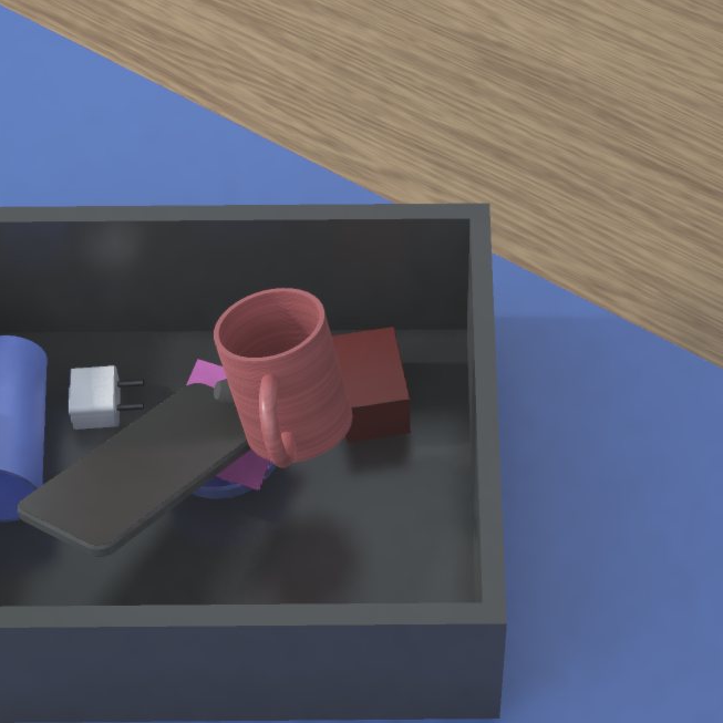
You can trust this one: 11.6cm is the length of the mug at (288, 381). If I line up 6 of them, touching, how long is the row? 69.6cm.
